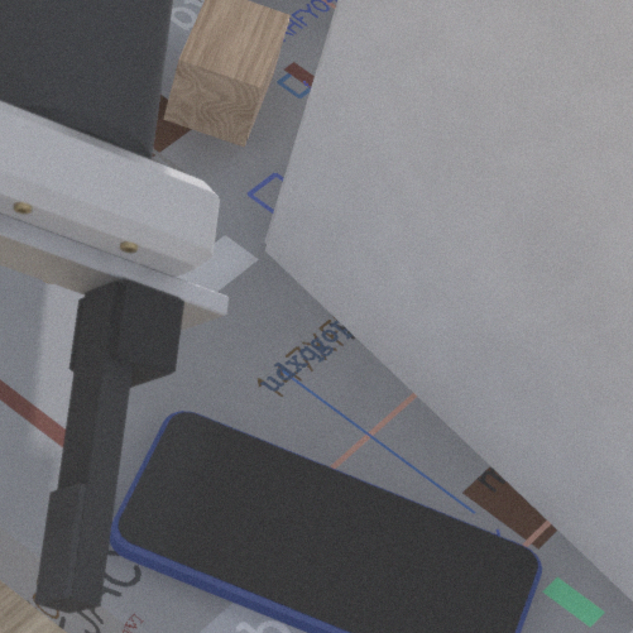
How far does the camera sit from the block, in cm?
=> 111.7cm.
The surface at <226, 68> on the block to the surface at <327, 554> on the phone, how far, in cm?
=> 22.1cm.
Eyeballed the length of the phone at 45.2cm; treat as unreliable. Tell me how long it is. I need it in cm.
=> 14.6cm.
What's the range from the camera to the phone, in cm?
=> 100.5cm.
